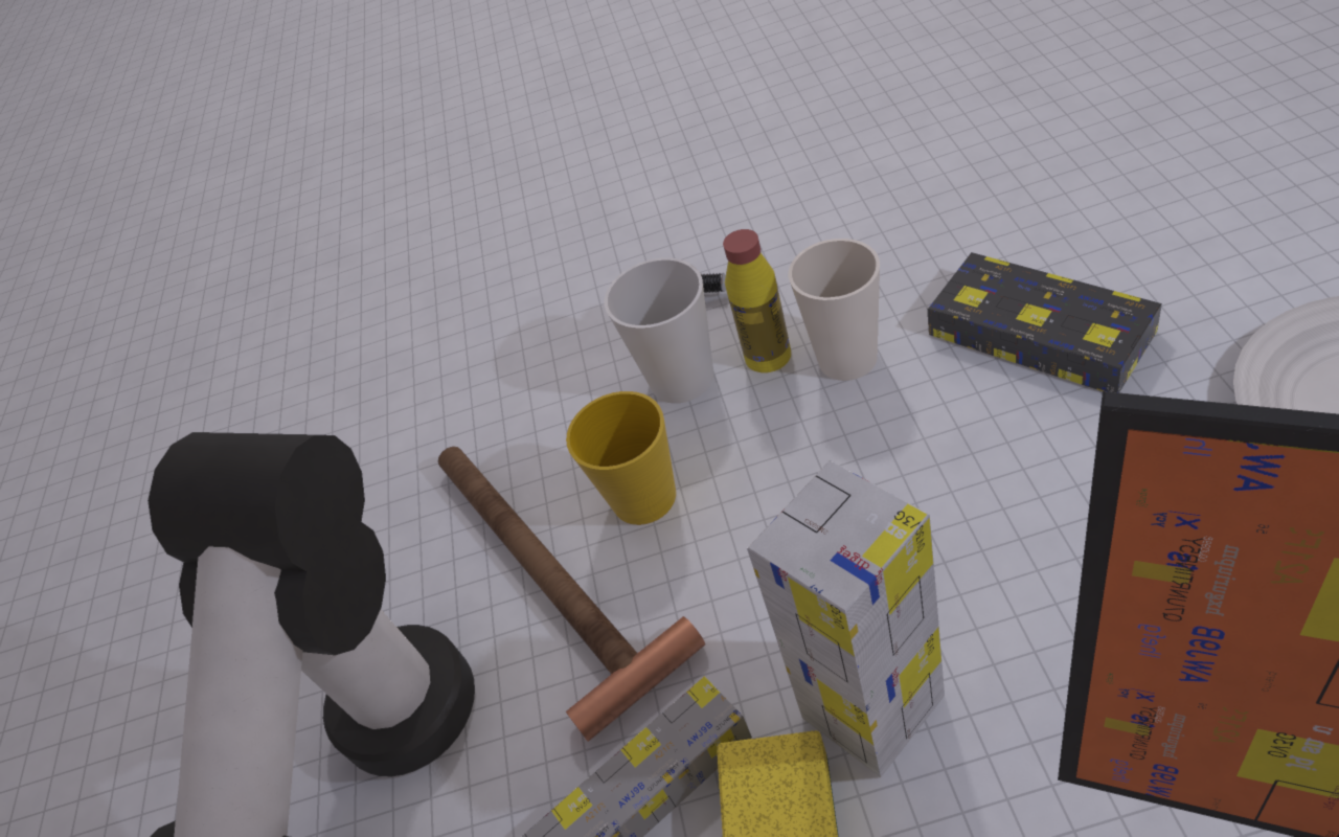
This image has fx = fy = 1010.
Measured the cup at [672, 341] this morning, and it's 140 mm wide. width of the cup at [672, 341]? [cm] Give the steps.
True size ≈ 14.0 cm (from the question)
Answer: 14.0 cm
